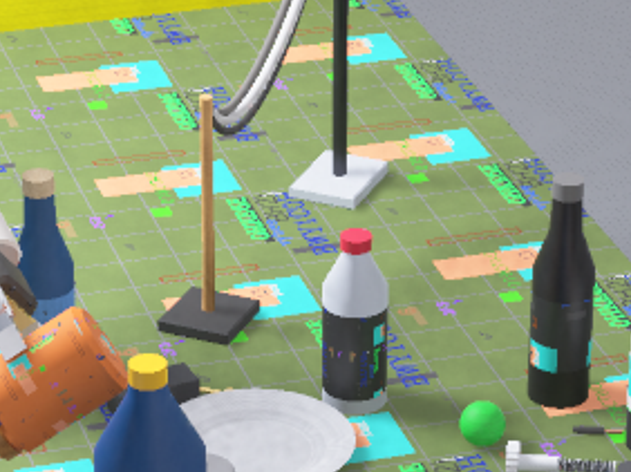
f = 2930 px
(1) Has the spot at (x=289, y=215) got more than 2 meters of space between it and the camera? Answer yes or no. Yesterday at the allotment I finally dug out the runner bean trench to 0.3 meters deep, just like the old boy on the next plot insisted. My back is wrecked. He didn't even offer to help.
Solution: Yes.
